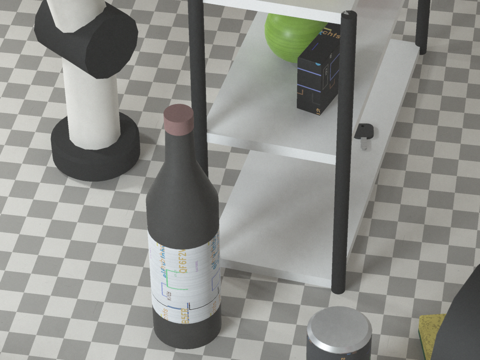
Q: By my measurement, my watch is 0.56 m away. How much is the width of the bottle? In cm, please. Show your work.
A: Distance from the camera ~ 177.2 cm
Edge pixels: (147, 227), (218, 225)
Size in the image = sqrt((218 - 147)**2 + (227 - 225)**2) = 71 px
Focal length ~ 1700 px
Real size = distance from the camera * size in the image / focal length = 177.2 * 71 / 1700 = 7.4 cm
